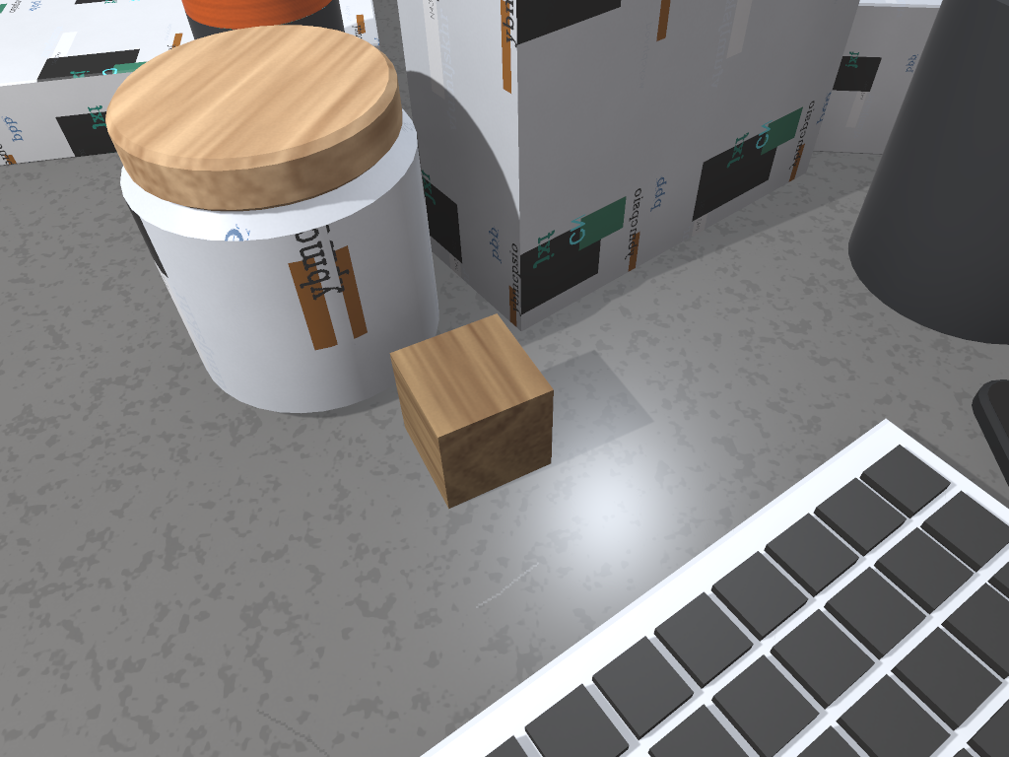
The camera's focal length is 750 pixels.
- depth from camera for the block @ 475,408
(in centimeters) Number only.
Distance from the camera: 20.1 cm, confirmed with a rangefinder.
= 20.1
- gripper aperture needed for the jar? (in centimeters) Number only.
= 7.6
